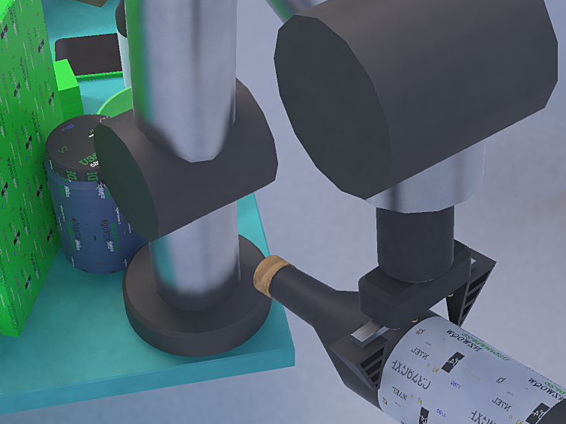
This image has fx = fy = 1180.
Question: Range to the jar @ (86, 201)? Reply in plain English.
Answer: Approximately 108.3 centimeters.

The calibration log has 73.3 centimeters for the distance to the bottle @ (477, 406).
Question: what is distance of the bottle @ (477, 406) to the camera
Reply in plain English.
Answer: That's 73.3 centimeters.

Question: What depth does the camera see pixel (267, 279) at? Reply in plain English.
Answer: The depth is 88.4 centimeters.

